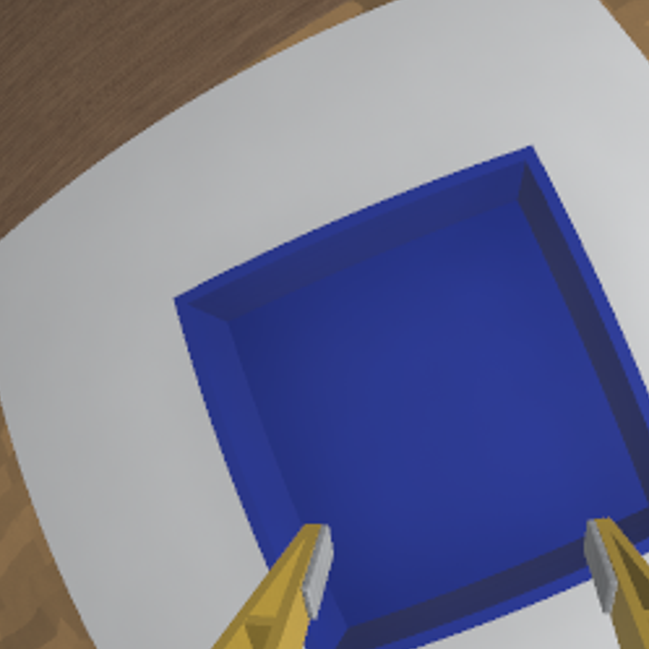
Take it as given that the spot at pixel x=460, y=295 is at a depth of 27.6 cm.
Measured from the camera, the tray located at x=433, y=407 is 26.9 cm away.
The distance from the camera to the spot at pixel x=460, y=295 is 27.6 cm.
